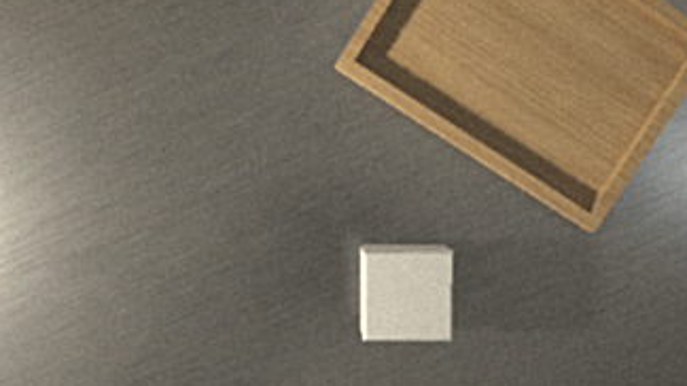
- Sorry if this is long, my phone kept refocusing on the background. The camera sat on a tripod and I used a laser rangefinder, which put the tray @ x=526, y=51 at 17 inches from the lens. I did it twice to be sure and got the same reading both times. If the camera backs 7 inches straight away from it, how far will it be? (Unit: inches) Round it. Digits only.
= 24
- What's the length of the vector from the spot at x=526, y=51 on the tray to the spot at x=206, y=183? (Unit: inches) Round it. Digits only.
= 6
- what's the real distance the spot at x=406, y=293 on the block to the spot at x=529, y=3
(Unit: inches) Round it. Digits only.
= 6
